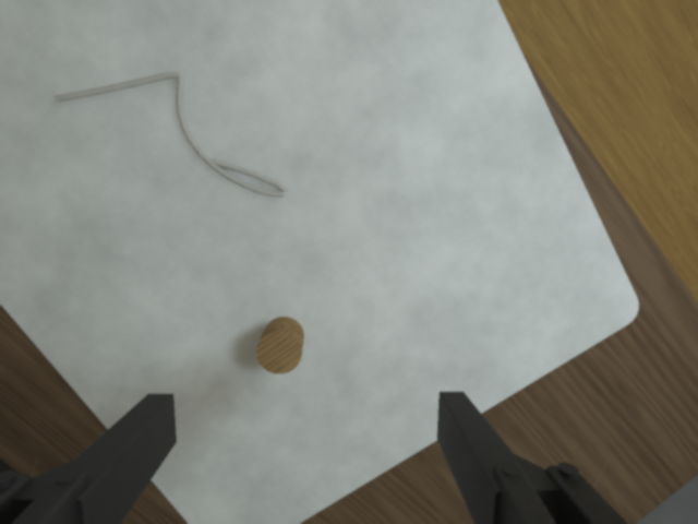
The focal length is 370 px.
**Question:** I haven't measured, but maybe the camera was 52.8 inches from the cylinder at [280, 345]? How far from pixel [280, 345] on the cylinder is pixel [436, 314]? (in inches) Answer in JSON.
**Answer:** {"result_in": 5}

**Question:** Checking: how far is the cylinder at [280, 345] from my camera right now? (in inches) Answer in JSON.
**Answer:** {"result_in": 10.1}

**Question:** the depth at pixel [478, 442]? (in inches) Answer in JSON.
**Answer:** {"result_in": 4.3}

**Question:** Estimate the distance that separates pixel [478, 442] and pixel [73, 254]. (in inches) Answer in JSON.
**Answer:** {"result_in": 11.6}

